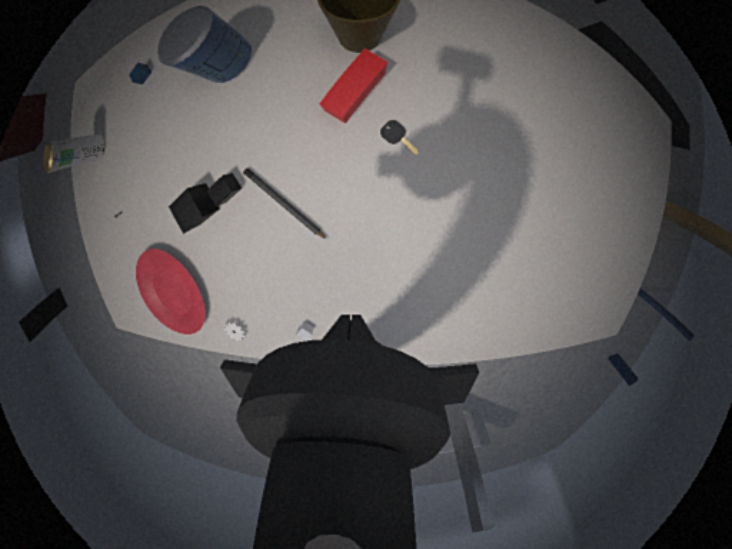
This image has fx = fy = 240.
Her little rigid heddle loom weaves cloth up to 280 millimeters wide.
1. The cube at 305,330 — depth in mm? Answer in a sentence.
The cube at 305,330 sits about 364 millimeters away.
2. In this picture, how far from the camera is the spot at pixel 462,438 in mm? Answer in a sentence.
I'd estimate 1122 millimeters.
